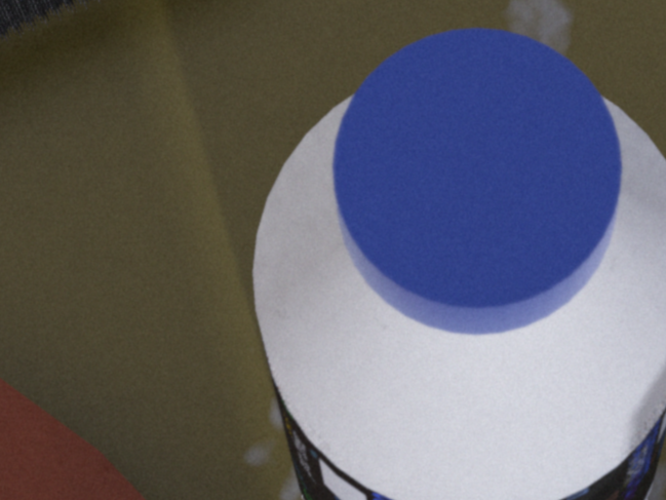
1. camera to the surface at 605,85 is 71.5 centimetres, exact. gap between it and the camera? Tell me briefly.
71.5 centimetres.
